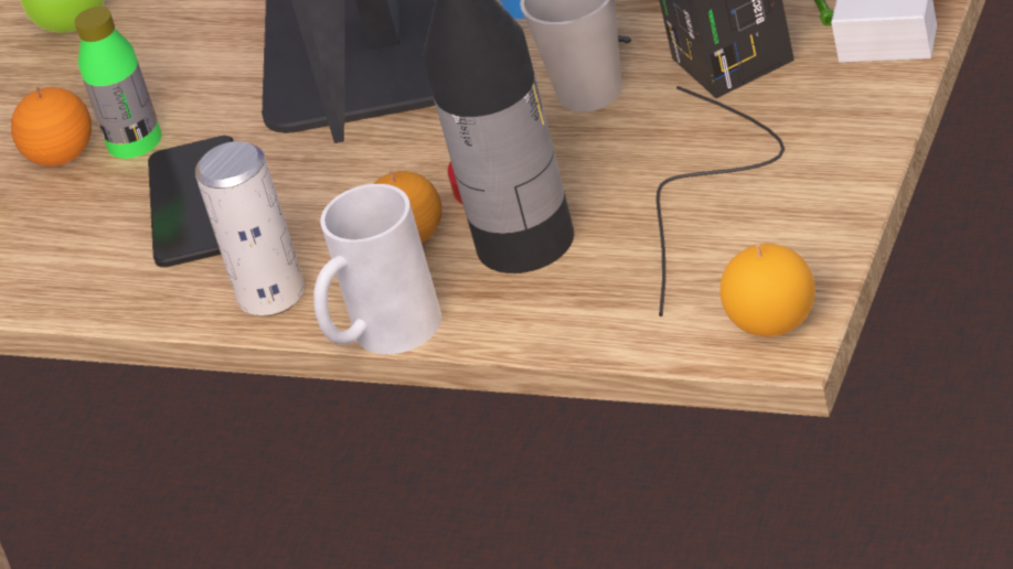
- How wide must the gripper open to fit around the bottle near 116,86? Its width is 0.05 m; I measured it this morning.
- 0.05 m
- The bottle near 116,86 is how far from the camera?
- 3.19 m
